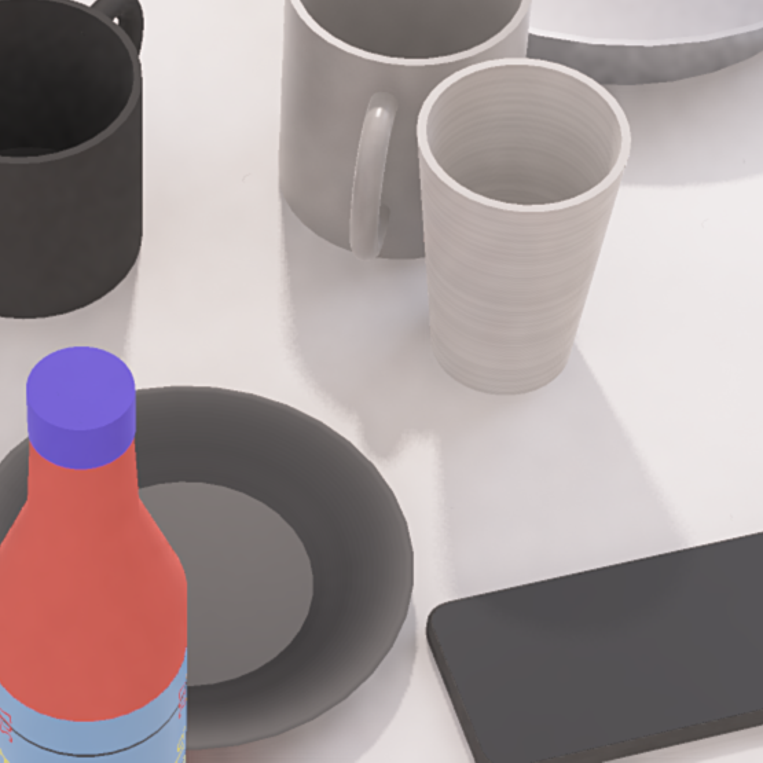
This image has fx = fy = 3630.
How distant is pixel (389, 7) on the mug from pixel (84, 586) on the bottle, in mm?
I'd say 394 mm.
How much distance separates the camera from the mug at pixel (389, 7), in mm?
Depth: 1360 mm.
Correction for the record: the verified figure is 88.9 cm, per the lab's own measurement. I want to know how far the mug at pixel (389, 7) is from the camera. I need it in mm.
You said it's 889 mm.
